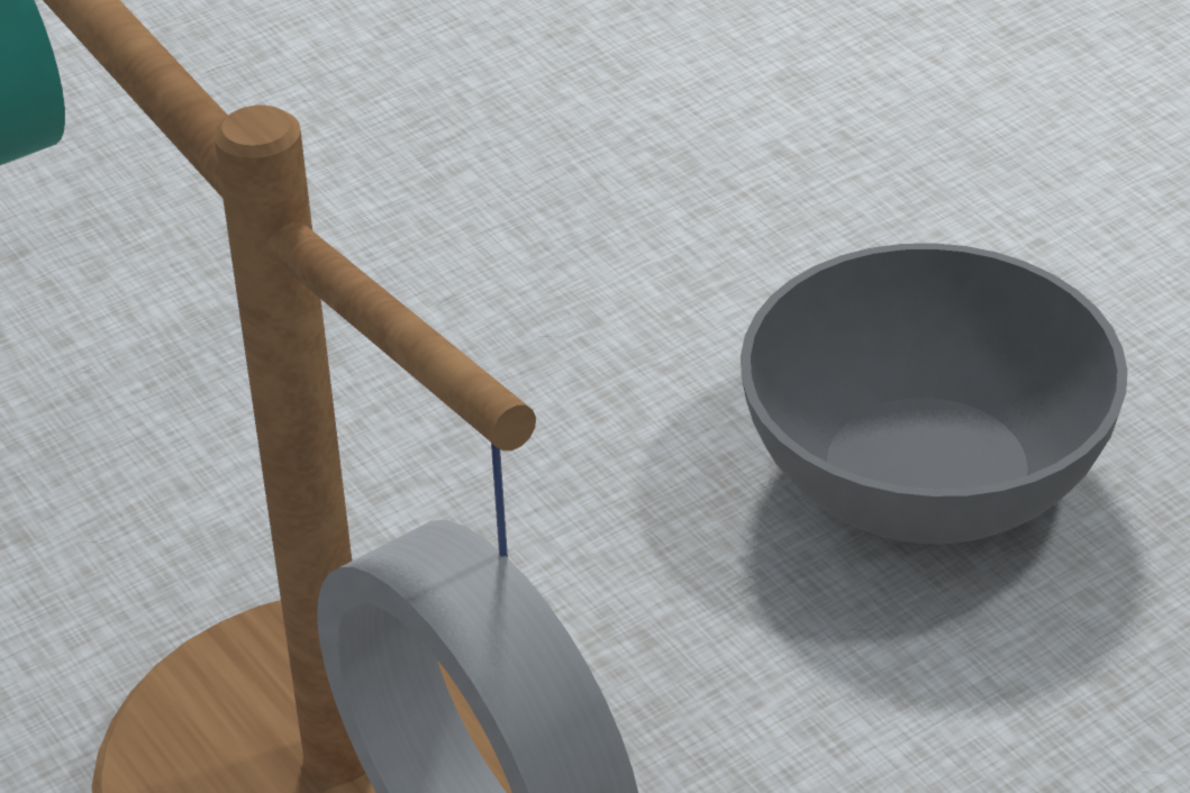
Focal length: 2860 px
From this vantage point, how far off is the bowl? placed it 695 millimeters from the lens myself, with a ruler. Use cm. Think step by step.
Distance from the camera ≈ 69.5 cm (from the question)
So the depth is 69.5 cm.
